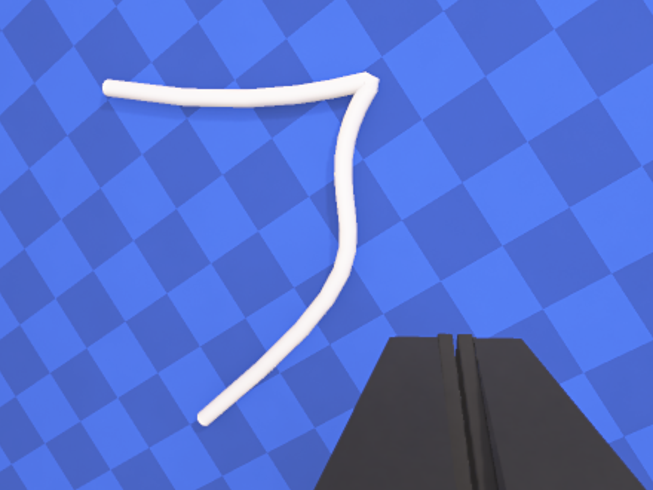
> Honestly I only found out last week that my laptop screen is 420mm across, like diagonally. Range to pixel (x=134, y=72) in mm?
232mm
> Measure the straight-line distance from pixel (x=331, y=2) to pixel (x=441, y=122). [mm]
53mm
